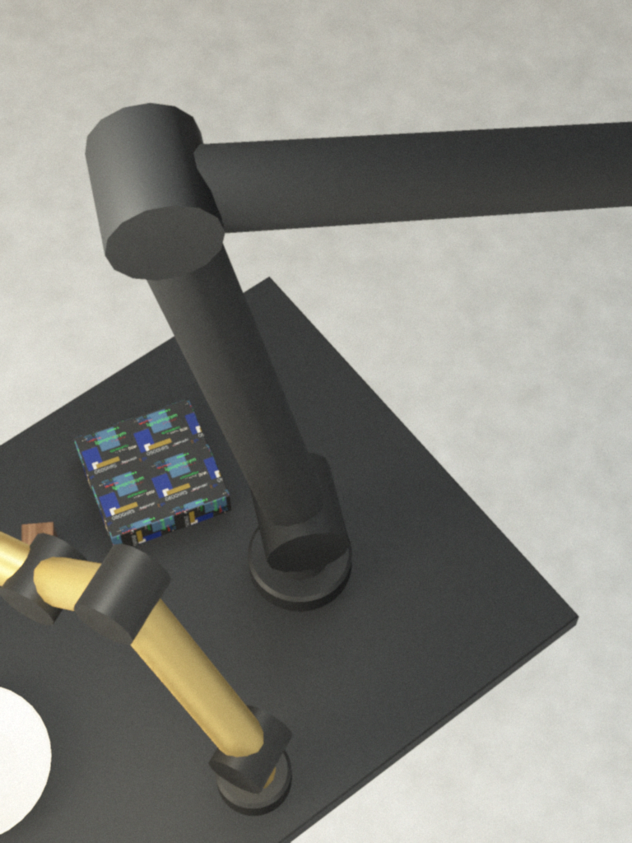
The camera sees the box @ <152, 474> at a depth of 1.84 m.
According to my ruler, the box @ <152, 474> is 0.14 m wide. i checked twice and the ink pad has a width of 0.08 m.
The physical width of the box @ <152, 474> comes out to 0.14 m.
